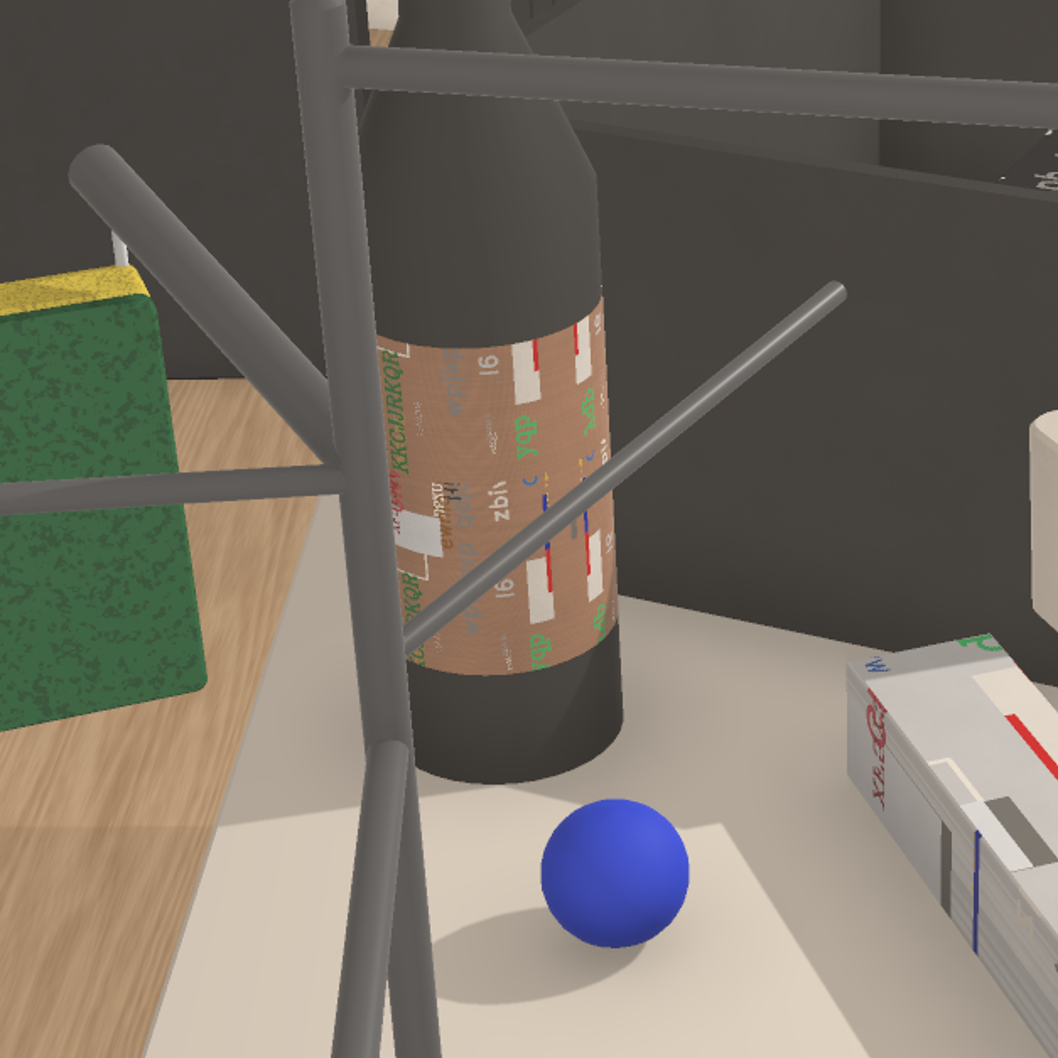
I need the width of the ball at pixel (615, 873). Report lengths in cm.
About 4.2 centimeters.

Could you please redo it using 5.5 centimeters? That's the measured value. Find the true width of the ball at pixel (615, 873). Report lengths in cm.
5.5 centimeters.

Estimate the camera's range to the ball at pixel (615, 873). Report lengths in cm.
About 111.9 centimeters.

